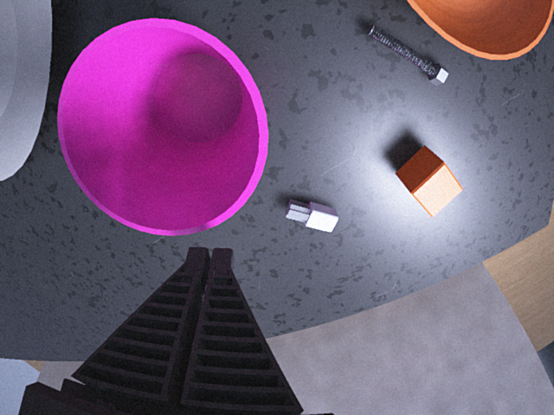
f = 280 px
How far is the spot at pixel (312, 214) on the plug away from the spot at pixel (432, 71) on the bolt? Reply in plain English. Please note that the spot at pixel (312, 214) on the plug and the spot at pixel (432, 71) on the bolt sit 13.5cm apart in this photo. It's 13.5cm.
